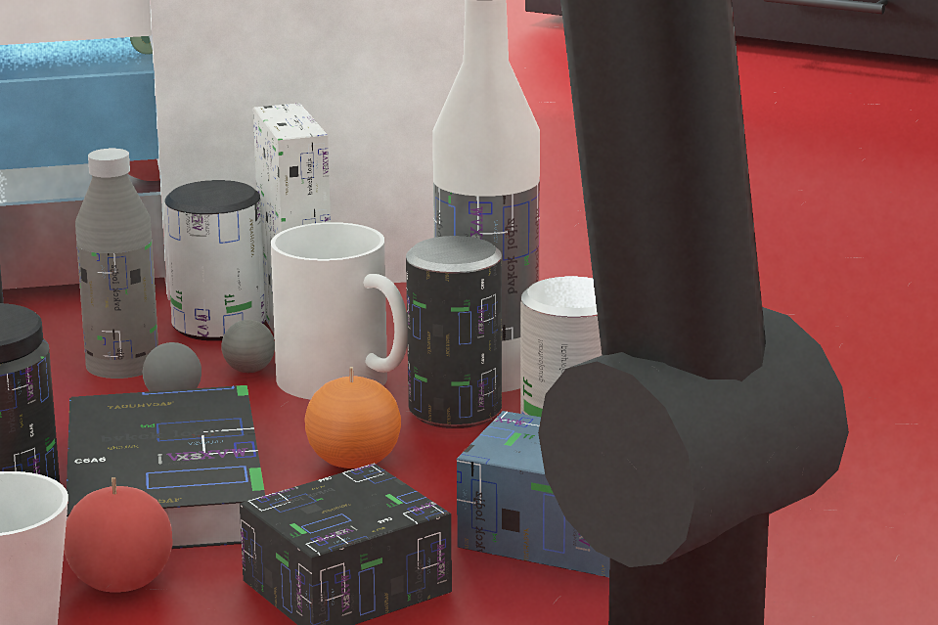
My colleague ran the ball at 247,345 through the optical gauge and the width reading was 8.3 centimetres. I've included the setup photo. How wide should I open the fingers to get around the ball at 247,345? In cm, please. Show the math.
Real size ≈ 8.3 cm (given)
So the width is 8.3 cm.
